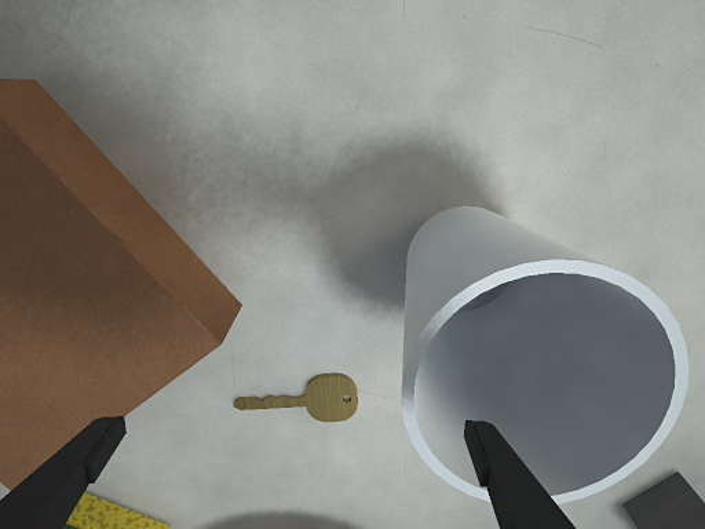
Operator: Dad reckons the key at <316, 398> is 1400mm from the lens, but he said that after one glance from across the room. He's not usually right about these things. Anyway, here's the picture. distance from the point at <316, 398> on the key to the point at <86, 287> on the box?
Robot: 107mm
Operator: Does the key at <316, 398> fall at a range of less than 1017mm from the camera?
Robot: Yes
